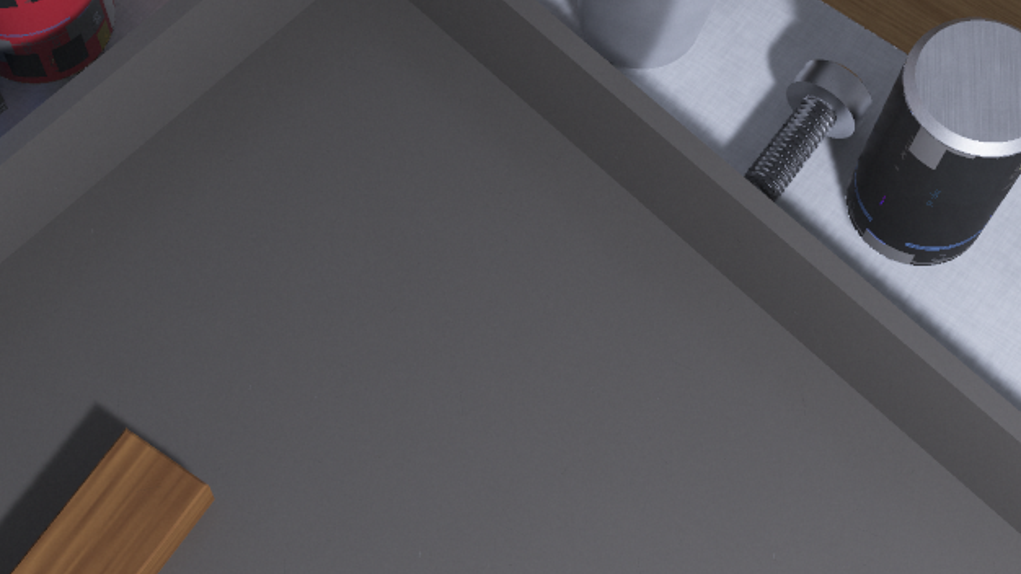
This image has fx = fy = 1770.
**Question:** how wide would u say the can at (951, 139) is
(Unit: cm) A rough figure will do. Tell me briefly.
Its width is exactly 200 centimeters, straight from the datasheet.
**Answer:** Roughly 6 centimeters. The 200 centimeters figure must have the wrong number or unit.

